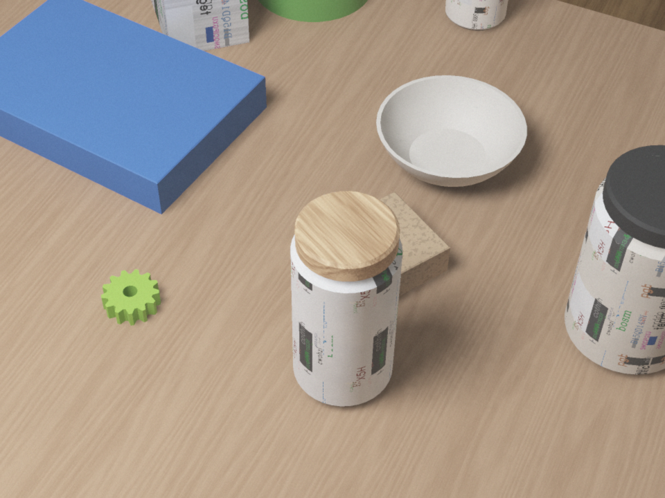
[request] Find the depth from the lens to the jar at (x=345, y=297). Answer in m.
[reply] 0.653
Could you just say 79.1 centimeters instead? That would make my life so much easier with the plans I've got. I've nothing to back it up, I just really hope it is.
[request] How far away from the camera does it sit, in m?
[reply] 0.653
